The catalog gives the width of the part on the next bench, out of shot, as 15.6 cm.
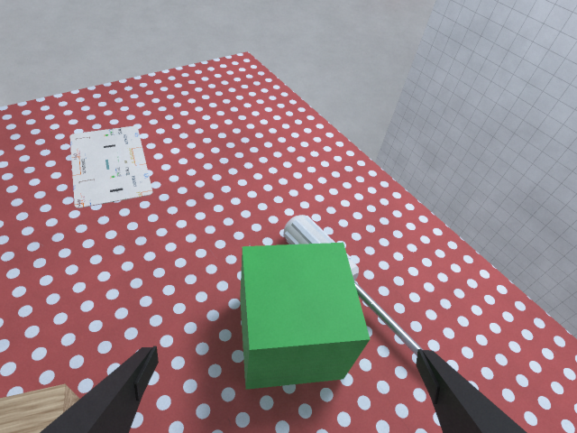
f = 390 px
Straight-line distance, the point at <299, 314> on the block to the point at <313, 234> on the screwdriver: 8.4 cm.
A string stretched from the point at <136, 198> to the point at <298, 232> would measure 12.7 cm.
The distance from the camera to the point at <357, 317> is 18.7 cm.
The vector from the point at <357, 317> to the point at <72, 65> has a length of 181 cm.
